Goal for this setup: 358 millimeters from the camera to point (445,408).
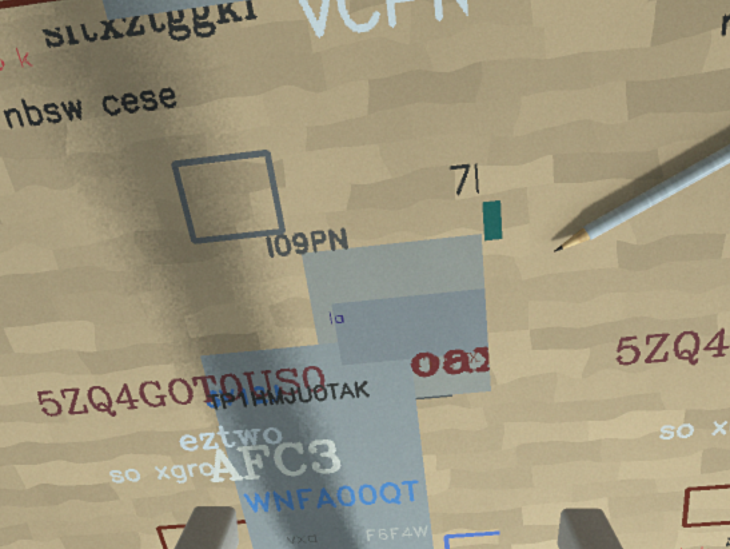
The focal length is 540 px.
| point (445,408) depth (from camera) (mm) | 331 |
